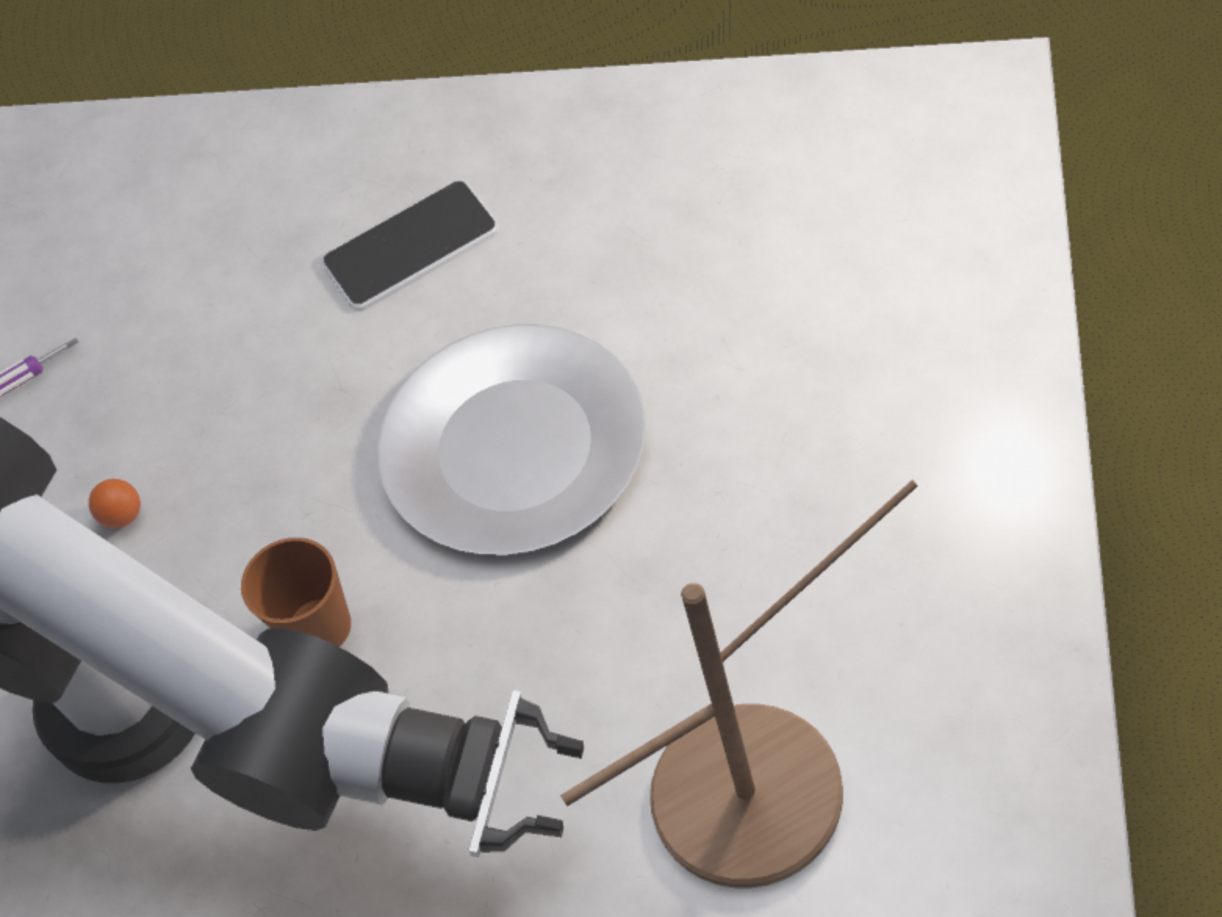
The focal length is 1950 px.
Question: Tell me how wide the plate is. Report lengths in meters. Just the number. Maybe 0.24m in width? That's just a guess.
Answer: 0.22

